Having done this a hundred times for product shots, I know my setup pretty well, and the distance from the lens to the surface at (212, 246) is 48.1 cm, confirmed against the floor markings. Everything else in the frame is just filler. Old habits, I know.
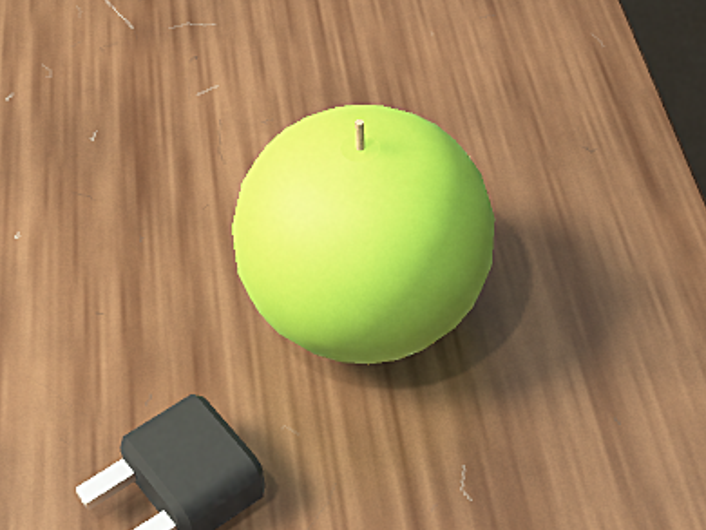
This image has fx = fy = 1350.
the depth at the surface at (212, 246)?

Relative to the camera, the surface at (212, 246) sits at a depth of 48.1 cm.

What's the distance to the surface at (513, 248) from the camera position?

Measured from the camera, the surface at (513, 248) is 47.5 cm away.

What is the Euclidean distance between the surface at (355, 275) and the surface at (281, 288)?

Straight-line distance, the surface at (355, 275) to the surface at (281, 288): 2.5 cm.

